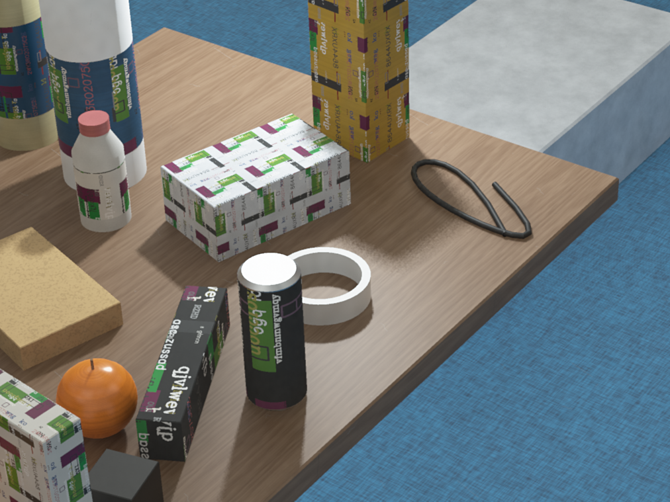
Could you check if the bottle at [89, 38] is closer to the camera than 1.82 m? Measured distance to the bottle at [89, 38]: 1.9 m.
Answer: no
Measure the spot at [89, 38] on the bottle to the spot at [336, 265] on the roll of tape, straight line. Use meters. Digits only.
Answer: 0.38
